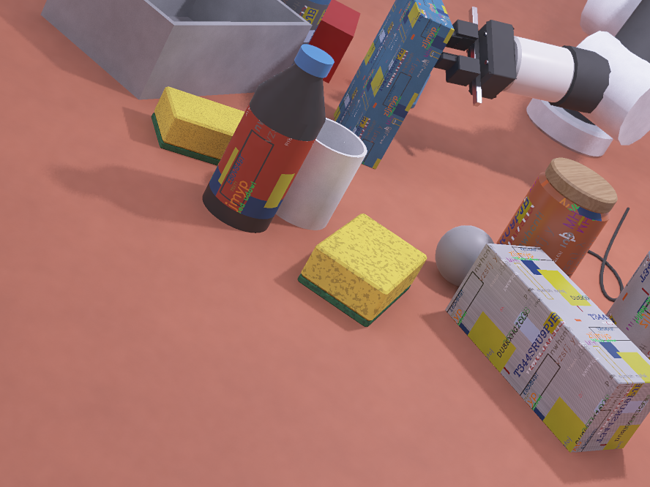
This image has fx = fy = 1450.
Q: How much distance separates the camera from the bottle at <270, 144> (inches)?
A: about 46.9 inches
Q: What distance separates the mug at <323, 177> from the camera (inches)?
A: about 49.8 inches
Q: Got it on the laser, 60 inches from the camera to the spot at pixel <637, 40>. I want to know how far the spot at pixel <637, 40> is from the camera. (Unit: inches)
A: 60 inches
